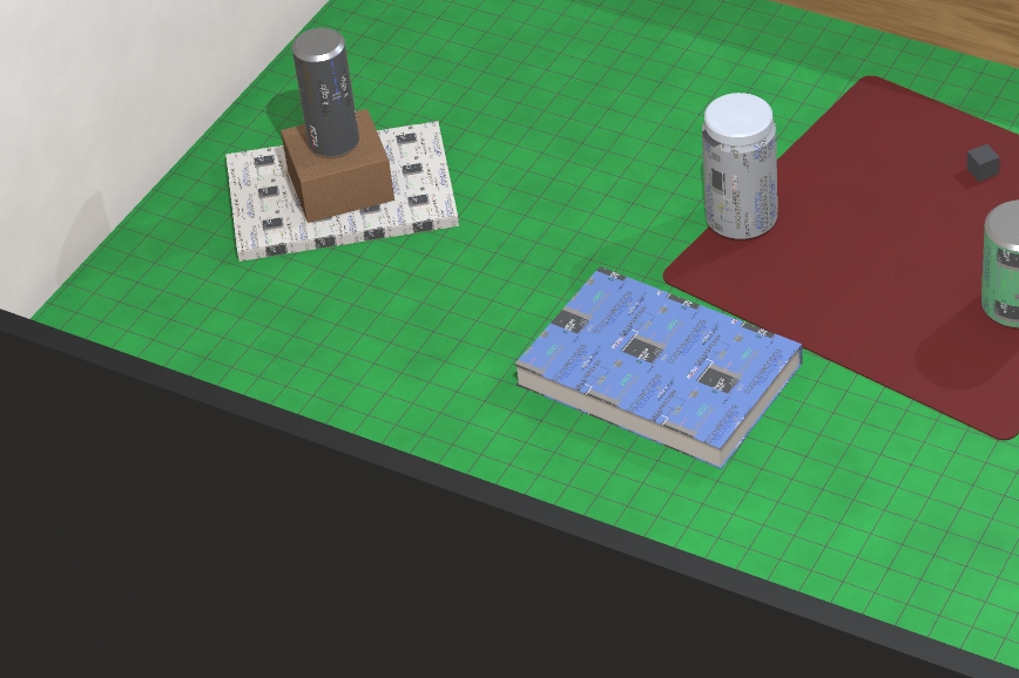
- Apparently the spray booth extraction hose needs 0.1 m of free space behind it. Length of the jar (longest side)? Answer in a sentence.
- I'd put the jar at 0.15 m.
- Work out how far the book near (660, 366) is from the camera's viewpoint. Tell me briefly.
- Approximately 2.68 m.
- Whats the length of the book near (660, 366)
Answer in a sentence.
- I'd say 0.23 m.
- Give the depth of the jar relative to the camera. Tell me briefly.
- Roughly 2.78 m.
